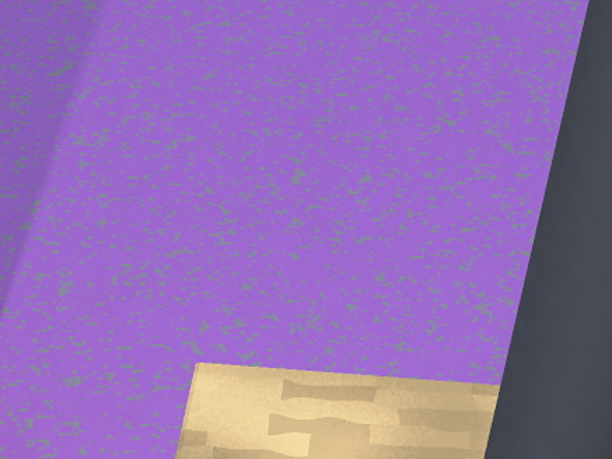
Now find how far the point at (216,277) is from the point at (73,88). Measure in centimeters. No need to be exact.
40 centimetres.
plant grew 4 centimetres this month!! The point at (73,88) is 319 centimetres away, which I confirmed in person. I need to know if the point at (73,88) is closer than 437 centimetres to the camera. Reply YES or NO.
YES.
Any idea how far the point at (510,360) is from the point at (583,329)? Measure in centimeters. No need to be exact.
3 centimetres.
